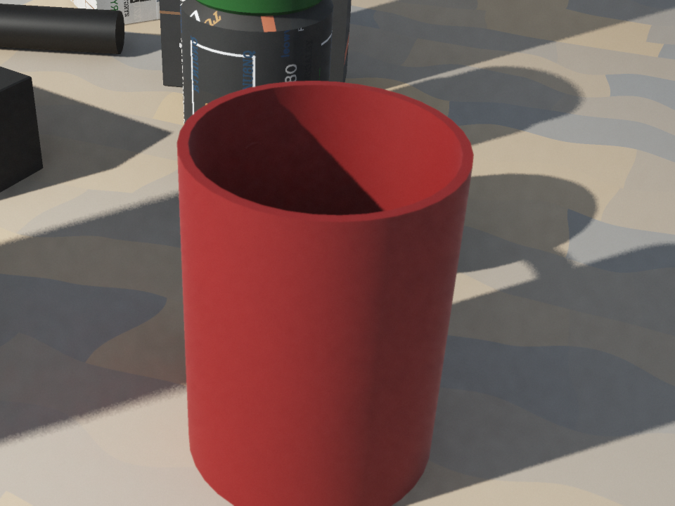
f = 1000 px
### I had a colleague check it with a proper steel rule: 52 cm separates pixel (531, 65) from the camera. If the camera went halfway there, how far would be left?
26 cm

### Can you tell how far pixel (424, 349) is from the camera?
24.2 cm

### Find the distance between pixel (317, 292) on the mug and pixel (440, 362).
5.4 cm

